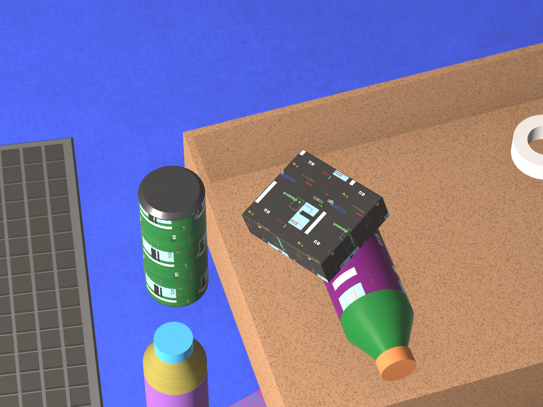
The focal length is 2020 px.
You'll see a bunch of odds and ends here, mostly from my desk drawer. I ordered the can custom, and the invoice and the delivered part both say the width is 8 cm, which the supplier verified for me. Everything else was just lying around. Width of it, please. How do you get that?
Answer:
True span ~ 8.0 cm (as stated)
There's nothing to calculate: the width is 8.0 cm.
